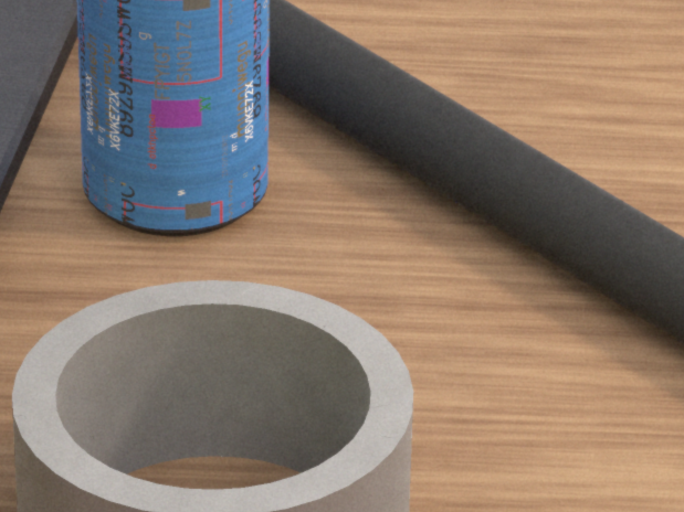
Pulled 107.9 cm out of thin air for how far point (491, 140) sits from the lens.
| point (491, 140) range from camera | 97.7 cm |
